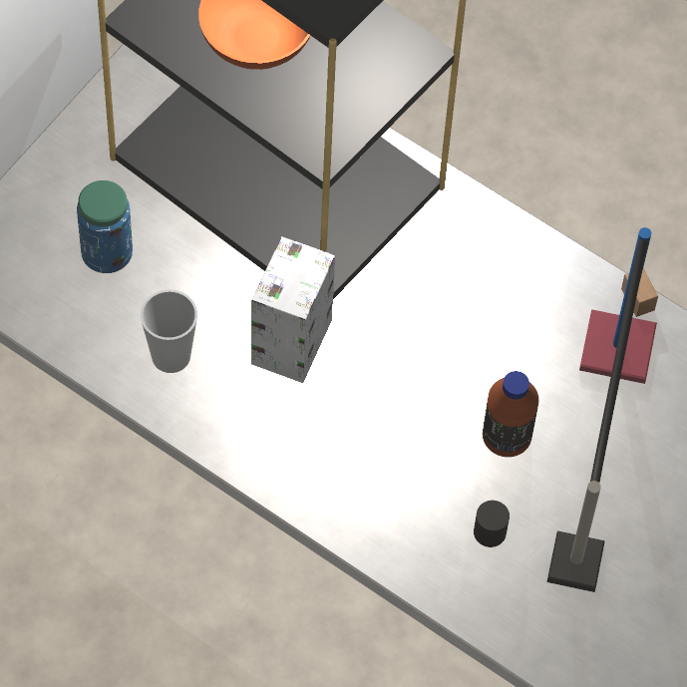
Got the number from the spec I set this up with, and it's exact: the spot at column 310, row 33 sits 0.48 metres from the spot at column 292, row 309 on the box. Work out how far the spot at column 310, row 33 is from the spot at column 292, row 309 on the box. 0.48 metres
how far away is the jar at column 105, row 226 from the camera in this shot 3.89 metres
